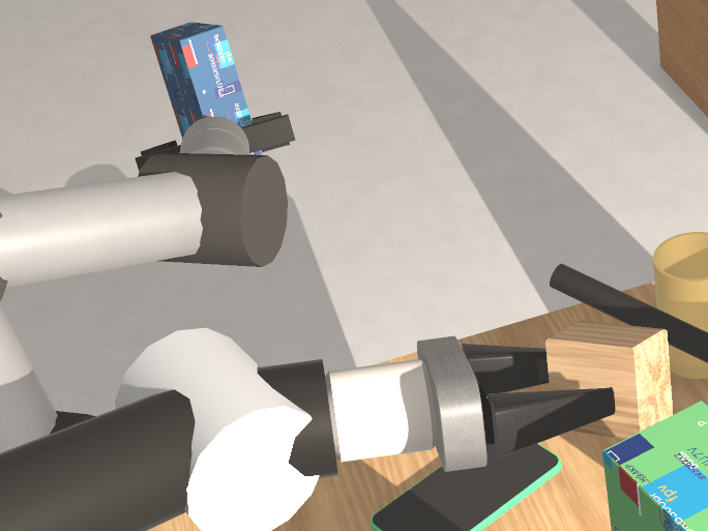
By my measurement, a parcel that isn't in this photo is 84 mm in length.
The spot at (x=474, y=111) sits 3040 mm from the camera.
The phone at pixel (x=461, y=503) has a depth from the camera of 1150 mm.
